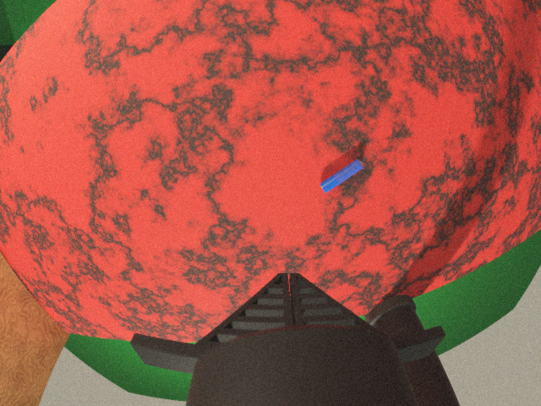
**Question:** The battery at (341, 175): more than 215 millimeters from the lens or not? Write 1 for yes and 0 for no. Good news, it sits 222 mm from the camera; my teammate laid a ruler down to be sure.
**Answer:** 1.

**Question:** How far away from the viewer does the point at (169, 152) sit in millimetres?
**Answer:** The distance from the camera to the point at (169, 152) is 214 millimeters.

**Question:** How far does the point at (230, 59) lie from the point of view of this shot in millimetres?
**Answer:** Relative to the camera, the point at (230, 59) sits at a depth of 177 millimeters.

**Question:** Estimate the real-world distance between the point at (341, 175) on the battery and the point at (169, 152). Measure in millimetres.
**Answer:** Straight-line distance, the point at (341, 175) on the battery to the point at (169, 152): 172 millimeters.

